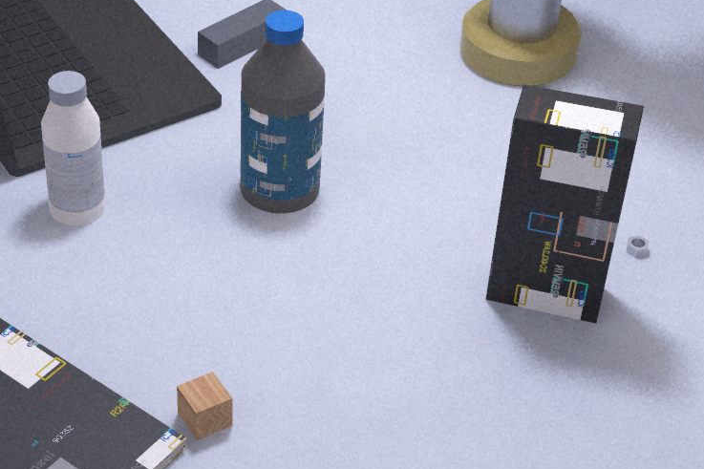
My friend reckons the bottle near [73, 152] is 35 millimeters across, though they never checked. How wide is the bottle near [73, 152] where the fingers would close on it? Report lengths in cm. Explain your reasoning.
Depth ≈ 127.2 cm
Edge pixels: (44, 150), (100, 145)
Span in pixels = √((100 - 44)² + (150 - 145)²) = 56 px
Focal length ≈ 1570 px
True span = depth × span in pixels / focal length = 127.2 × 56 / 1570 = 4.5 cm
